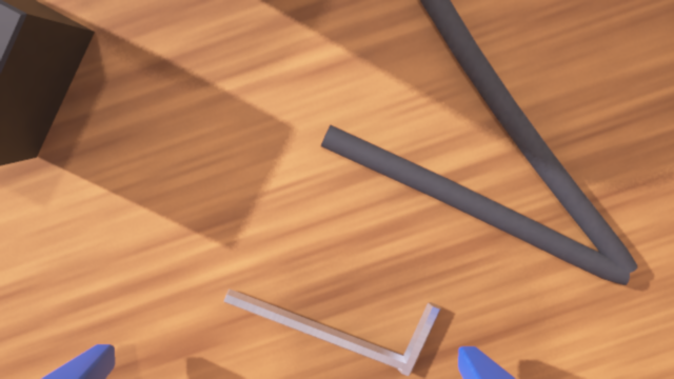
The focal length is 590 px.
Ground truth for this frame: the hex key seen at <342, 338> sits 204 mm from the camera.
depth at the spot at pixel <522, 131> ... 190 mm
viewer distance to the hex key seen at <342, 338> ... 204 mm
